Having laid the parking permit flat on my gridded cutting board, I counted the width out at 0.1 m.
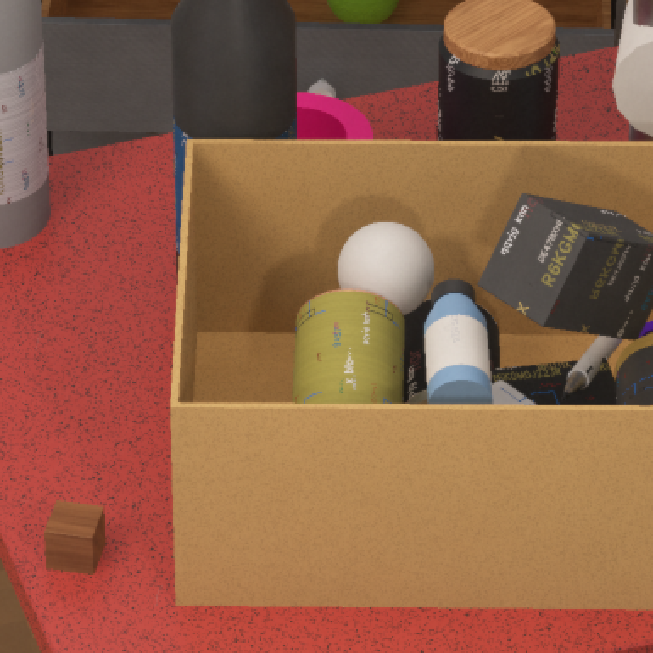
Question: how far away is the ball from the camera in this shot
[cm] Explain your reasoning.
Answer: Real size ≈ 6.3 cm
Opposite edges: (346, 244), (431, 282)
Size in the image = sqrt((431 - 346)^2 + (282 - 244)^2) = 93 px
Focal length ≈ 4430 px
Distance = focal length * real size / size in the image = 4430 * 6.3 / 93 = 300.1 cm
